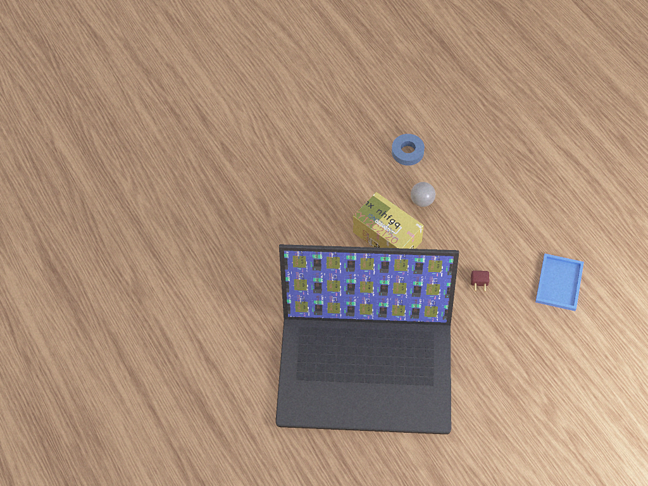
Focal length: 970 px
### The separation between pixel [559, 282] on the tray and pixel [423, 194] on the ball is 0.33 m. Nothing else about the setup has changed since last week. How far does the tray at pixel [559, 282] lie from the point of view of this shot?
1.96 m

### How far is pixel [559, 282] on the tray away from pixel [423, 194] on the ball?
0.33 m

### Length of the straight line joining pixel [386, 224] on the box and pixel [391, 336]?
0.23 m

